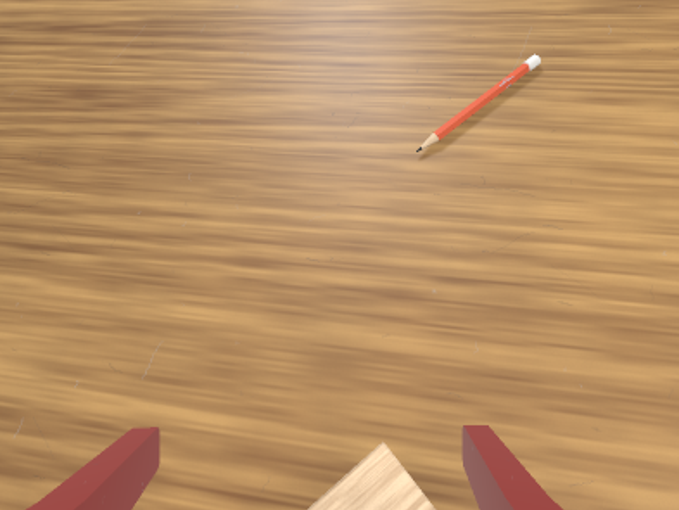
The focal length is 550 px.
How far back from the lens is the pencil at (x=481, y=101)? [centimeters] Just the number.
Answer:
38.5
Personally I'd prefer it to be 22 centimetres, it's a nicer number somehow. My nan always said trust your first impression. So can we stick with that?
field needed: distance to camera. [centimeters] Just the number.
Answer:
38.5
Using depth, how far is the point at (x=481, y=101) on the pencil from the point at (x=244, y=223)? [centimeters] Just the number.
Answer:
19
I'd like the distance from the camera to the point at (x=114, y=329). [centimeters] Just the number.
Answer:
35.6
